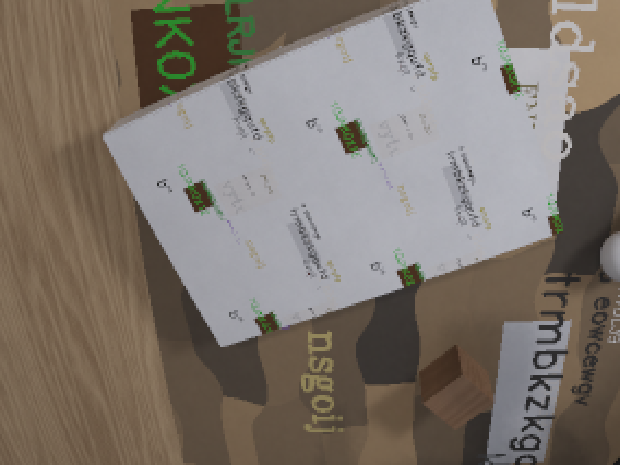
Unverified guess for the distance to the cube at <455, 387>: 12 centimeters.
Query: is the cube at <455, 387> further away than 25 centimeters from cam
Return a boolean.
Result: True
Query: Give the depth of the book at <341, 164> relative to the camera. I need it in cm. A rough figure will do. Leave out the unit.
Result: 32
